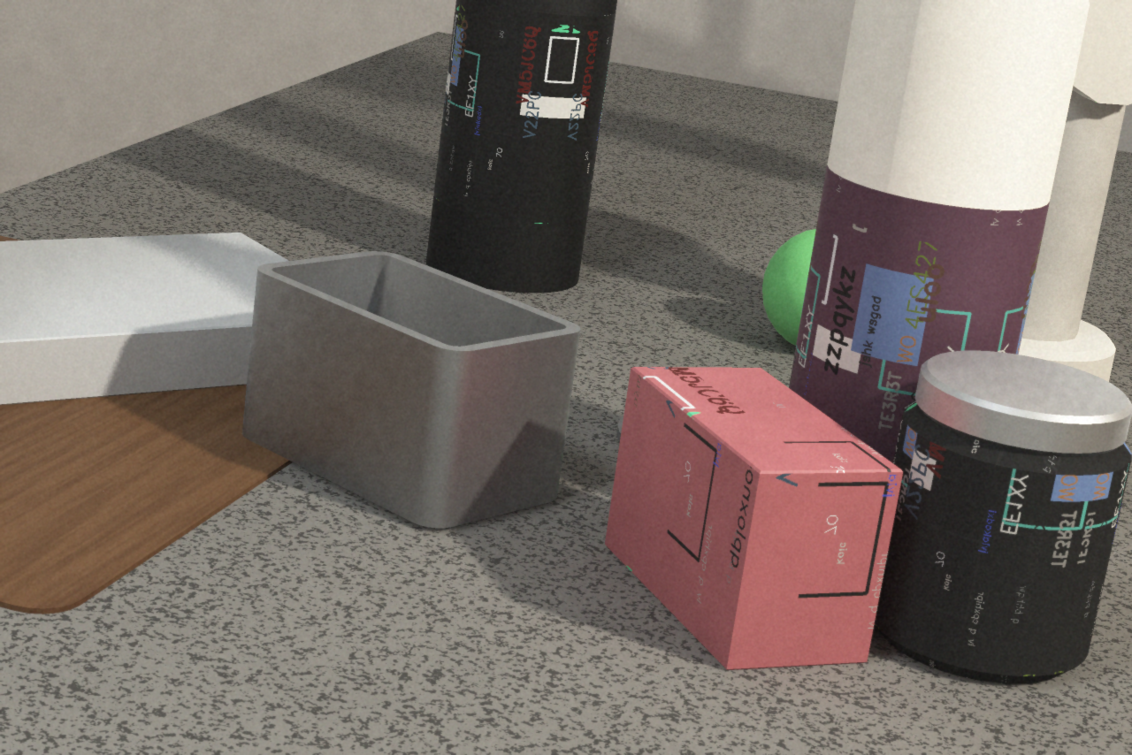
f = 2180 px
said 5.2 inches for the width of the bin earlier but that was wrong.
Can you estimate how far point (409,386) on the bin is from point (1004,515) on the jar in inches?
9.2 inches
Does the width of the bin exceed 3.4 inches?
yes
